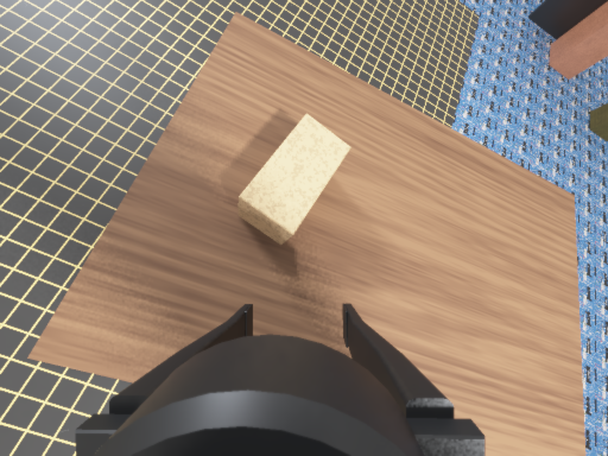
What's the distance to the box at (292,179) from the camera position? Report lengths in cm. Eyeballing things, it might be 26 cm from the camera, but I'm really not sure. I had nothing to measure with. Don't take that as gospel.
17.7 cm
